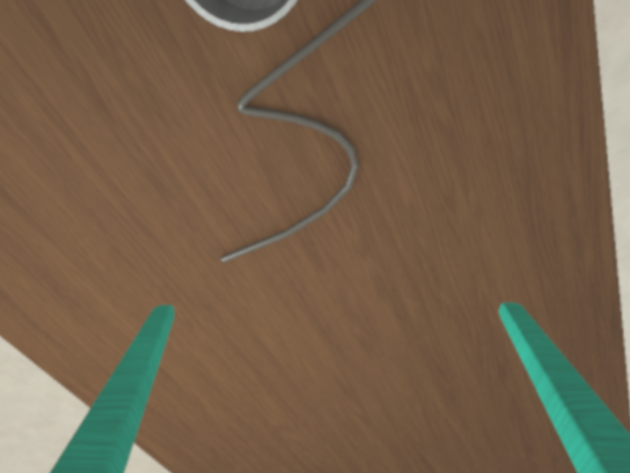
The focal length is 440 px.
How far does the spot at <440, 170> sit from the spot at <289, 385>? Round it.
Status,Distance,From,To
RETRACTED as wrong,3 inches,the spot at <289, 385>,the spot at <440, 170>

11 inches.

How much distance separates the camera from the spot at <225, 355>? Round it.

18 inches.

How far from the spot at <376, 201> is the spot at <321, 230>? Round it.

2 inches.

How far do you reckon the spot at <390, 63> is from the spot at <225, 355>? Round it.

13 inches.

